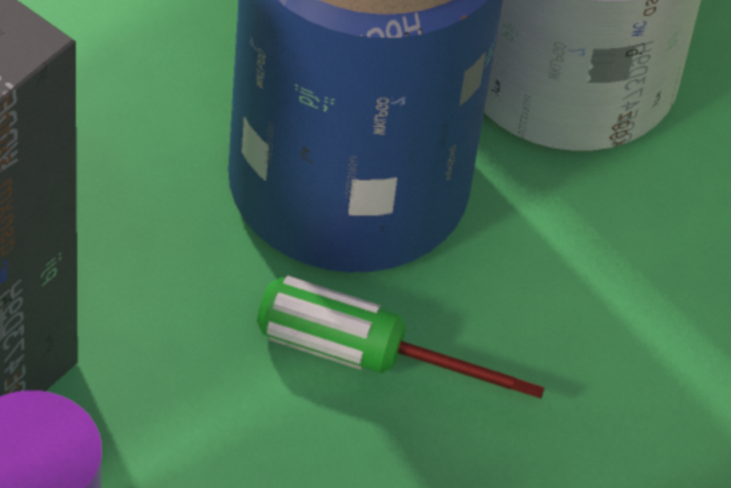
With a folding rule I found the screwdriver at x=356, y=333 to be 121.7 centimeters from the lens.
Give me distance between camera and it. That's given as 121.7 centimeters.
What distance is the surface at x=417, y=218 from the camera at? It's 123.9 centimeters away.
